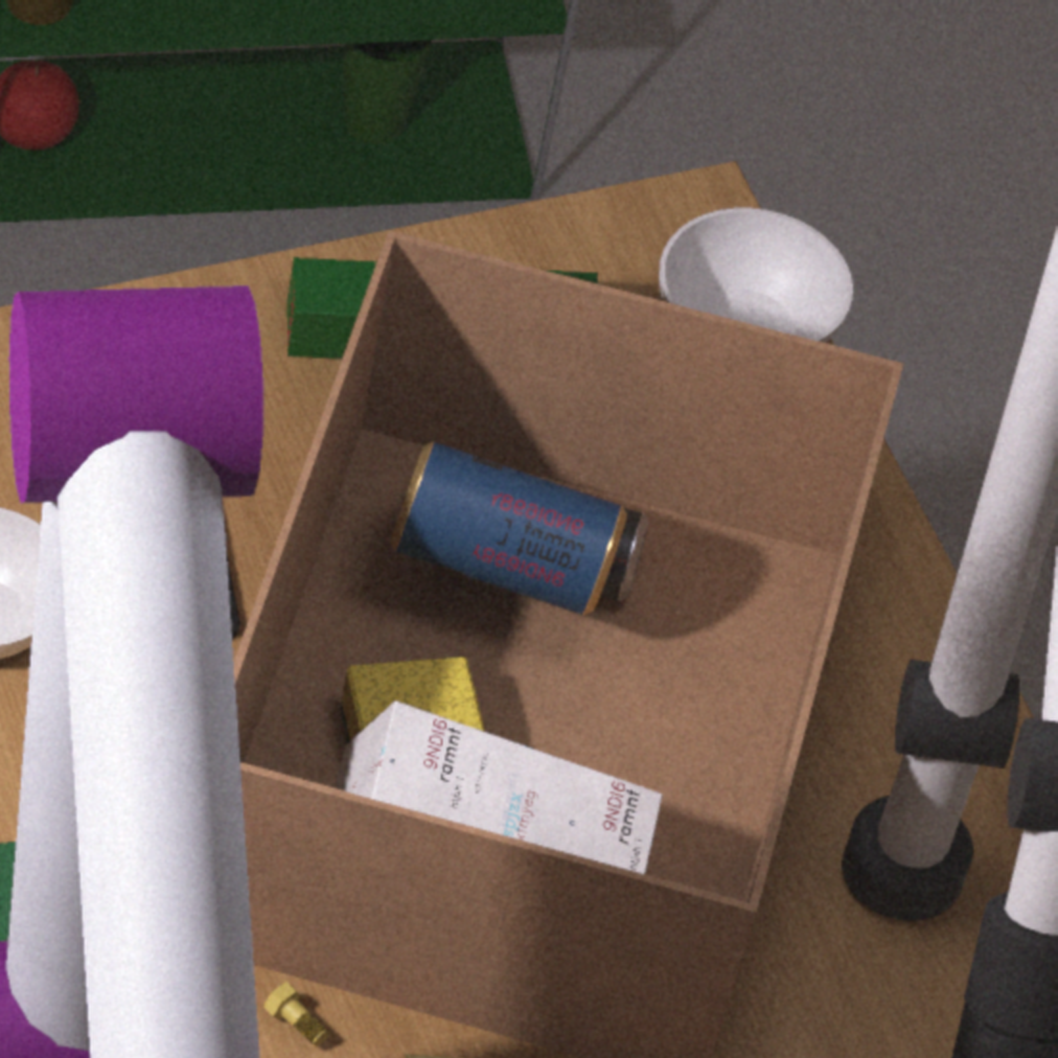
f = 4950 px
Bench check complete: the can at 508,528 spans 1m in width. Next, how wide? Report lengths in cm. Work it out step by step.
1m can't be right, so I'll go by the picture.
Depth ≈ 280.4 cm
Edges: (490, 584), (527, 475)
Size in the image = sqrt((527 - 490)^2 + (584 - 475)^2) = 115 px
Physical size = depth * size in the image / focal length = 280.4 * 115 / 4950 = 6.5 cm
